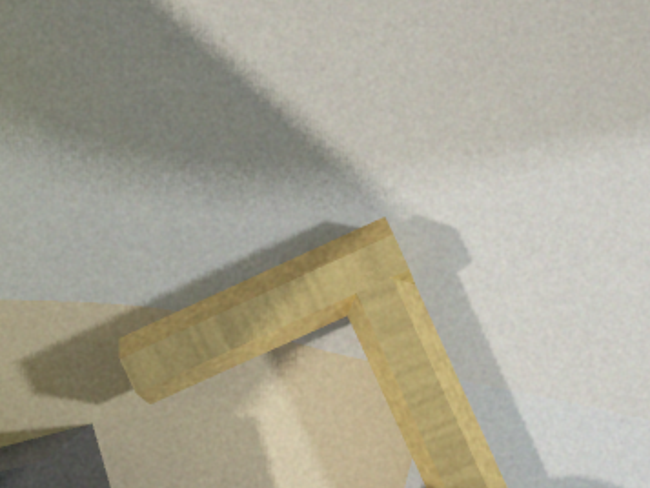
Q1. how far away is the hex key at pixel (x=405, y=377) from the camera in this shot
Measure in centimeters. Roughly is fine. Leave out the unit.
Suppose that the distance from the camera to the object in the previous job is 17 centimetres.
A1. 10

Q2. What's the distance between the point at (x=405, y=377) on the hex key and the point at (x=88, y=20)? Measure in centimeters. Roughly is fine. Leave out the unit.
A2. 5

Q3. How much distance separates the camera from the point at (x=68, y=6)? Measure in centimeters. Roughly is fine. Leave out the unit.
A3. 11

